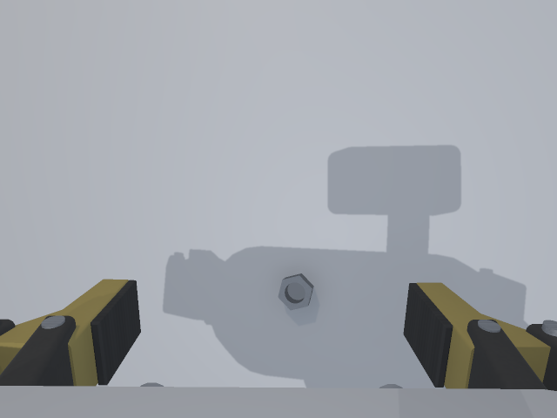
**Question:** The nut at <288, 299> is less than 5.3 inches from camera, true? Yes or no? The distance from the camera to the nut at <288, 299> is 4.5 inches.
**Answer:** yes

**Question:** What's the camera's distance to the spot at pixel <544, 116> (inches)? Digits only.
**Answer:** 4.1

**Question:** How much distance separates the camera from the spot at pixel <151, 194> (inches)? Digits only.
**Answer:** 5.1

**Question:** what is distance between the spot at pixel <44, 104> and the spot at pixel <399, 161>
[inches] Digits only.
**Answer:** 5.4

